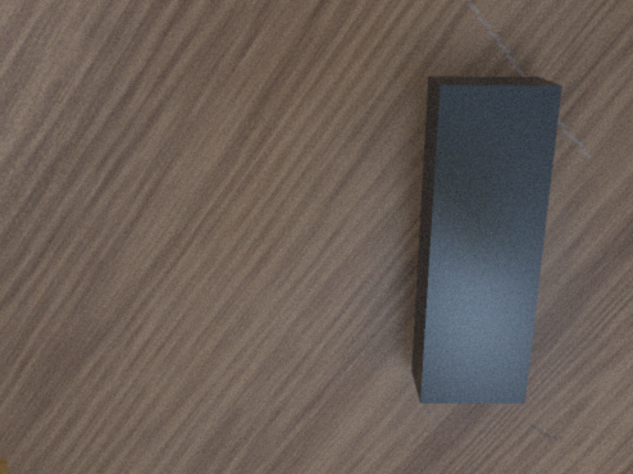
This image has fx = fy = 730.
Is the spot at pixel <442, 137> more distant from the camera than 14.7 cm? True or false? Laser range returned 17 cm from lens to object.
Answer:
true
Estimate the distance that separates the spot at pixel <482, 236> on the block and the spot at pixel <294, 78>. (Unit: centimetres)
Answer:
6
